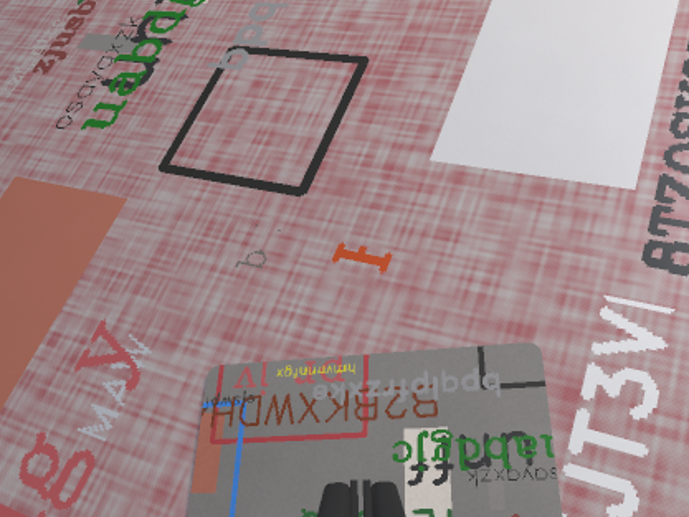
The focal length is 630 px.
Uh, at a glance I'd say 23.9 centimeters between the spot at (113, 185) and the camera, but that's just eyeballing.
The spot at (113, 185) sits 21.4 centimeters from the camera.
